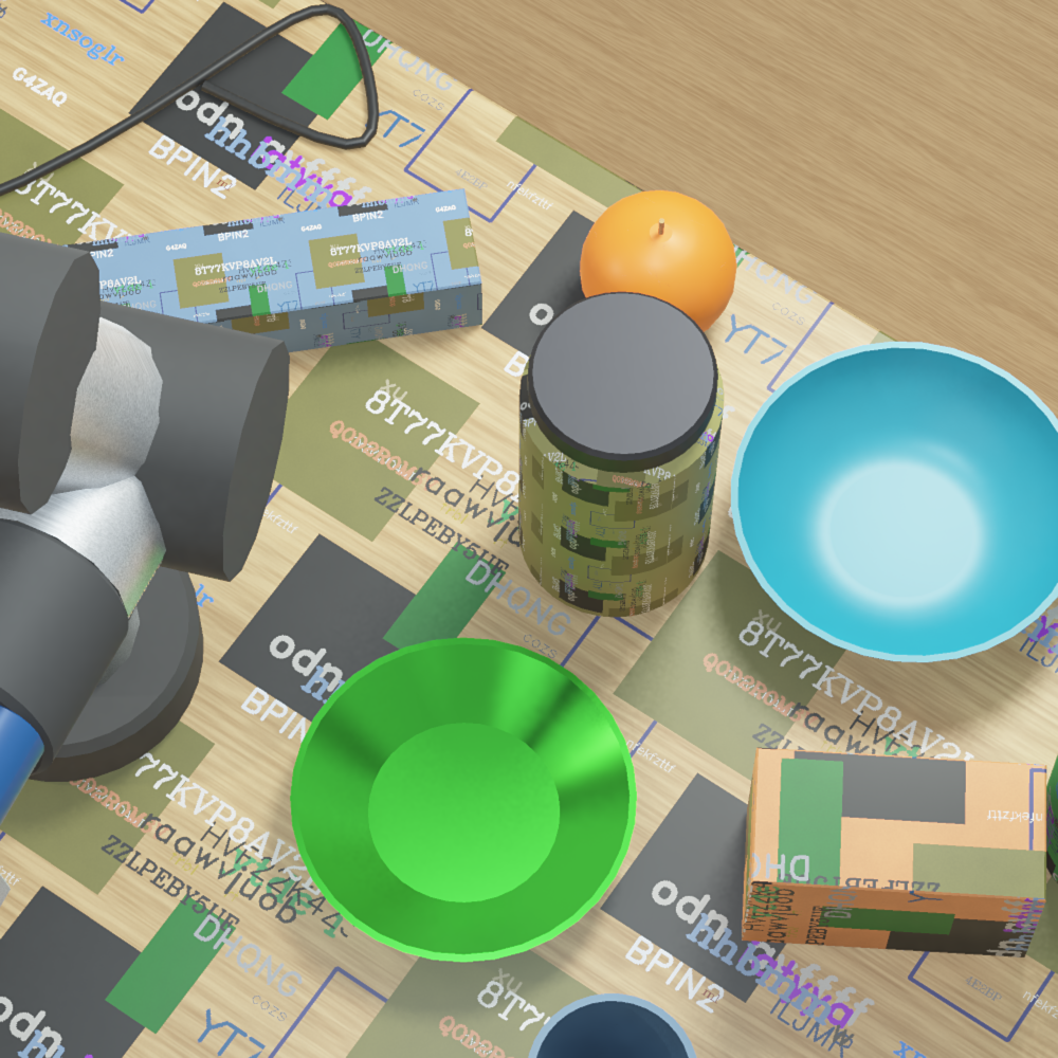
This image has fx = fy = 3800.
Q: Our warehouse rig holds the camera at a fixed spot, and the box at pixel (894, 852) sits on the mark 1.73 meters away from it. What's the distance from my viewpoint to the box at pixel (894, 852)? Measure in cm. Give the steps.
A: Depth ≈ 173.0 cm (as stated)
Answer: 173.0 cm
